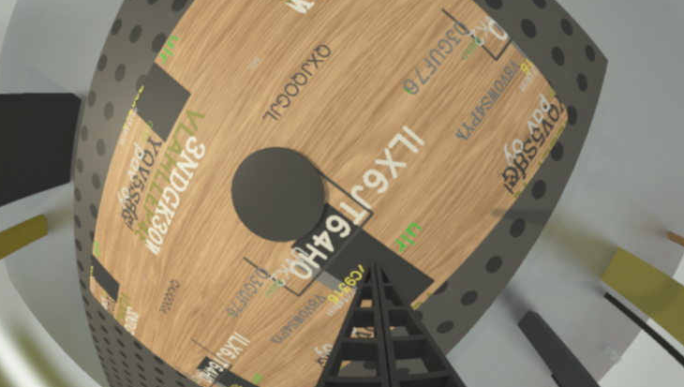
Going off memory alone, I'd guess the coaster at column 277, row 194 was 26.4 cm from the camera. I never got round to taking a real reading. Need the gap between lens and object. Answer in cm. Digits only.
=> 23.3
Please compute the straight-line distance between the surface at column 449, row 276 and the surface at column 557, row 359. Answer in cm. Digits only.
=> 132.8
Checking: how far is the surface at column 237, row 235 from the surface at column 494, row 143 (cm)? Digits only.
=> 27.1
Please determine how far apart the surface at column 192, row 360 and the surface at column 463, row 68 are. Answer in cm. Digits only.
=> 53.4
